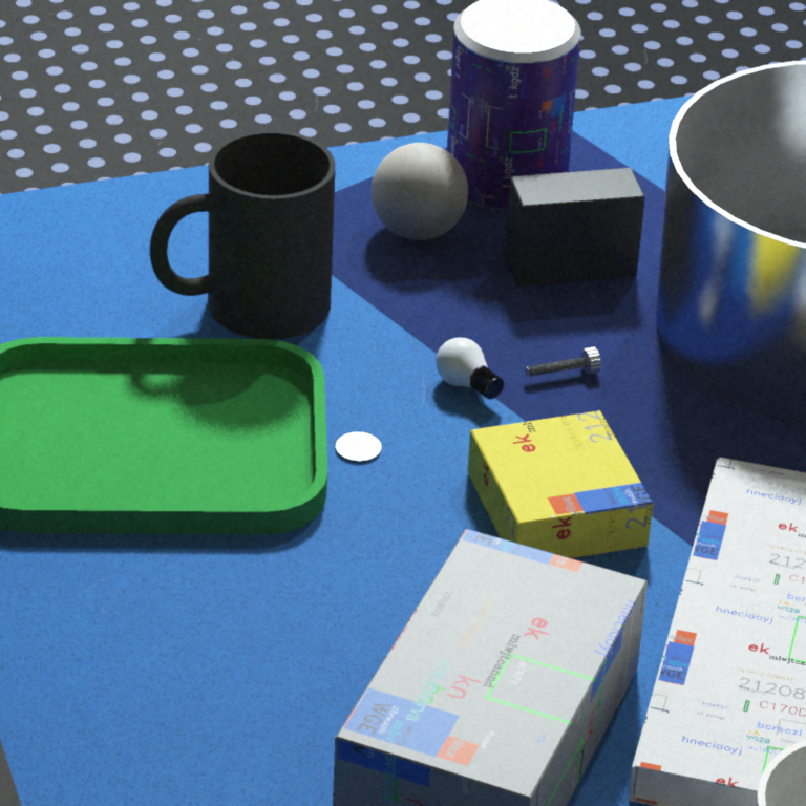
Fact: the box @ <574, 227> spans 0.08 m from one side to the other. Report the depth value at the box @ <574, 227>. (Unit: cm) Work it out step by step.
Real size = 8.0 cm, as given
Edges: (506, 232), (641, 221)
Apparent size = √((641 - 506)² + (232 - 221)²) = 135 px
Focal length ≈ 3080 px
Distance from the camera = focal length · real size / apparent size = 3080 · 8.0 / 135 = 182.5 cm
